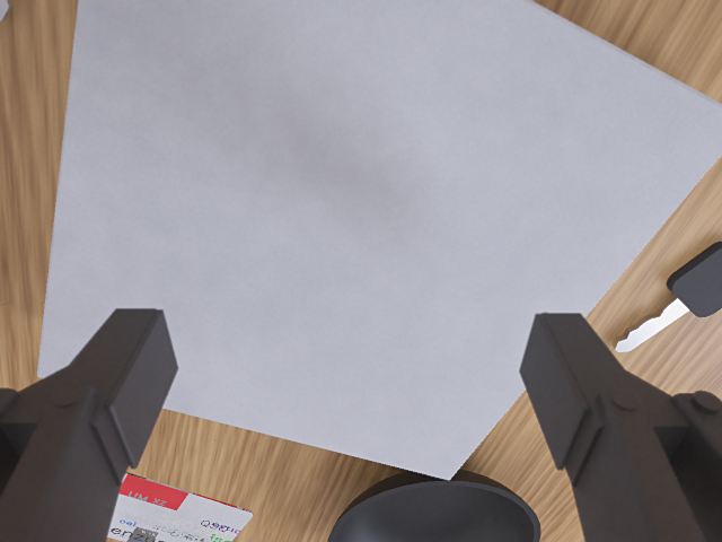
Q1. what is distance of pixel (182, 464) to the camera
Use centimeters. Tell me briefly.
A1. It's about 21.4 cm away.

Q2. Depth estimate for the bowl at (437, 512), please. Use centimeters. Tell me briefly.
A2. Around 23.2 cm.

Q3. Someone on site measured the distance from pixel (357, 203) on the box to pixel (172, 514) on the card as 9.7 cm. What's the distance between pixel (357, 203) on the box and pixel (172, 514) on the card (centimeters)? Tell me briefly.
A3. Straight line: 9.7 cm.

